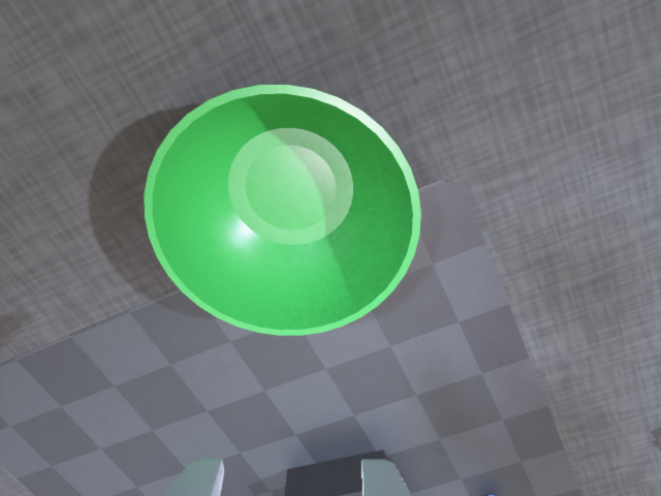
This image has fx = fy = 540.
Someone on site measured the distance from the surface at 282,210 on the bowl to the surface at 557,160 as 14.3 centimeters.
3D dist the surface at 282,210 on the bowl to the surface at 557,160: 14.3 centimeters
